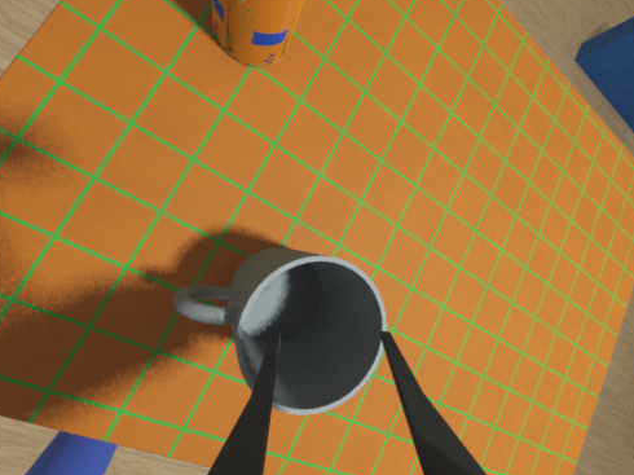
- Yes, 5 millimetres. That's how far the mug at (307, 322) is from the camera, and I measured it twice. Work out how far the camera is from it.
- 5 millimetres can't be right. It looks like about 278 millimetres.
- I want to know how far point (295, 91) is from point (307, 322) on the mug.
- about 222 millimetres
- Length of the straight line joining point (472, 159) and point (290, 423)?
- about 357 millimetres
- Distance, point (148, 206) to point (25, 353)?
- about 134 millimetres
